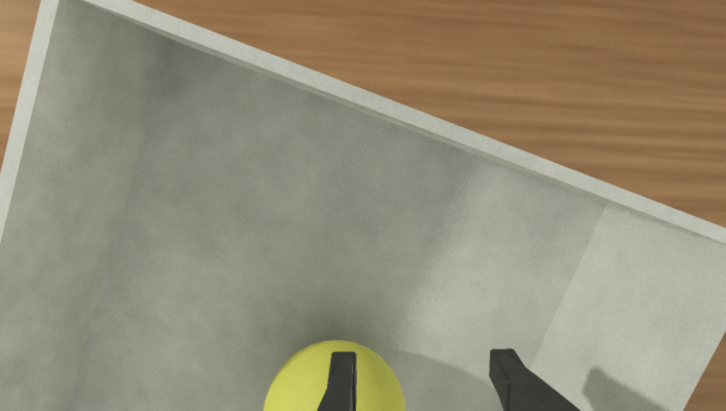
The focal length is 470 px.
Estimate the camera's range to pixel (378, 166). It's 199 mm away.
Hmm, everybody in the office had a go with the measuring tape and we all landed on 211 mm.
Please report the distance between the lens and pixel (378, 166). The answer is 211 mm.
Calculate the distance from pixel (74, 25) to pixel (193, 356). 155 mm
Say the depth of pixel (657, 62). 211 mm from the camera.
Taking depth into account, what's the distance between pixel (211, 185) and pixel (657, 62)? I get 207 mm.
